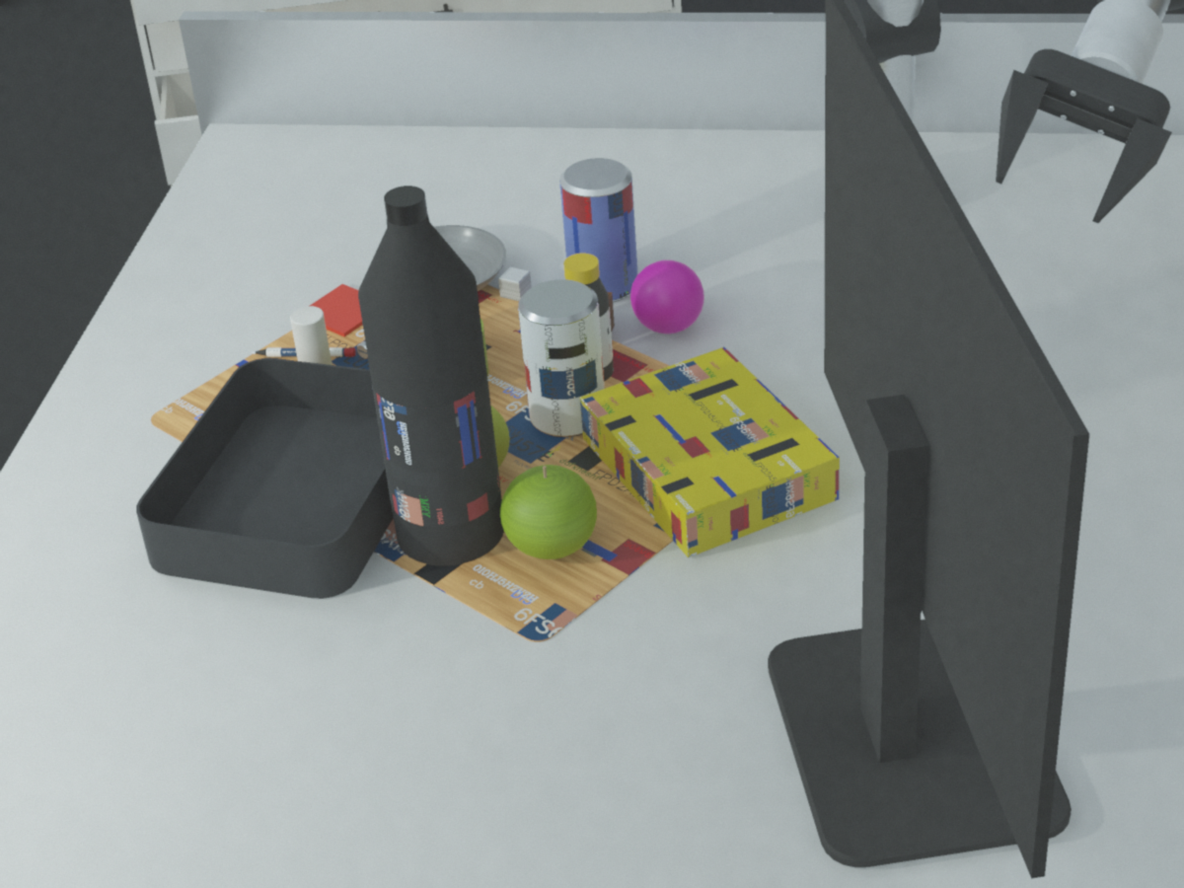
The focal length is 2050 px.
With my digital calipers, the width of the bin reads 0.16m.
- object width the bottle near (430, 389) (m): 0.07
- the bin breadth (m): 0.16
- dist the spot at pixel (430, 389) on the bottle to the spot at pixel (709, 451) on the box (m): 0.21
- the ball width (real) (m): 0.06
